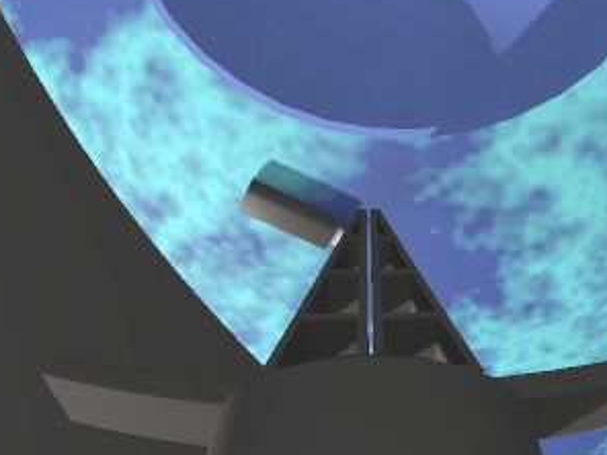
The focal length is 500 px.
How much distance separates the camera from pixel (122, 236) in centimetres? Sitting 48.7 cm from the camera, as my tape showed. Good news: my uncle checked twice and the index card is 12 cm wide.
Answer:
48.7
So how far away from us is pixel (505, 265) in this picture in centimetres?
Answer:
19.1
